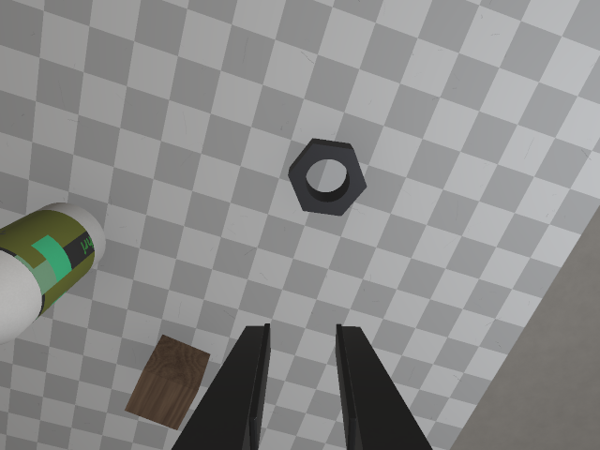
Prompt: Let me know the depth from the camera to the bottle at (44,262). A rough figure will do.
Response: ~8 in

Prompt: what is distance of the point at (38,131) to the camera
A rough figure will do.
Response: ~9 in

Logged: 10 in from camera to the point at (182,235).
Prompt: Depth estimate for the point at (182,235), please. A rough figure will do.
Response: 10 in

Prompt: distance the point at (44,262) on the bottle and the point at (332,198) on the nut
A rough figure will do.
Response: ~6 in

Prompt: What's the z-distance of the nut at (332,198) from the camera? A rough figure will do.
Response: ~9 in

